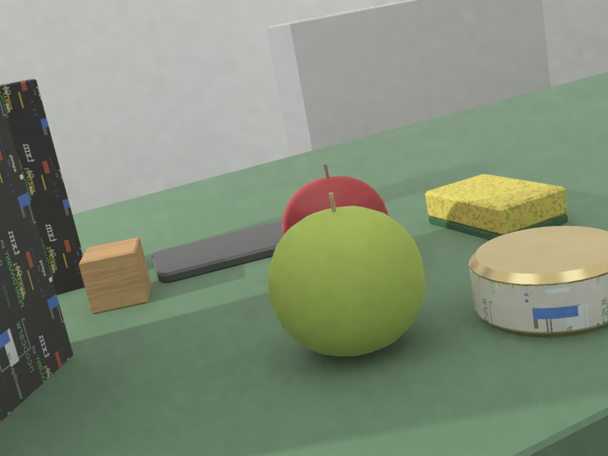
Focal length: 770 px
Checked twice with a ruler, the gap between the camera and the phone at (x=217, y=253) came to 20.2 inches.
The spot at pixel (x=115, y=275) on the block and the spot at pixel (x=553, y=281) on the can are 10 inches apart.
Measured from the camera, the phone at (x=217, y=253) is 20.2 inches away.
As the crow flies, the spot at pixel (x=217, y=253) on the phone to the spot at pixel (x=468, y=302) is 7.7 inches.
